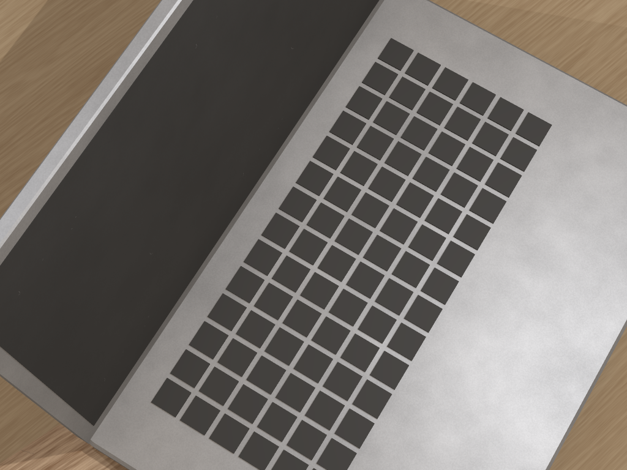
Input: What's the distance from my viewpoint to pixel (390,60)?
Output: Somewhere near 721 millimeters.
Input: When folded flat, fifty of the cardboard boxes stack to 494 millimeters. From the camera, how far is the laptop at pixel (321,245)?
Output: Roughly 683 millimeters from the viewpoint.
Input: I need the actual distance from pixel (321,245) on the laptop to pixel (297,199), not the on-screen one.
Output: My estimate is 31 millimeters.
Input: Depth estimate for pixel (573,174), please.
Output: 699 millimeters from the camera.
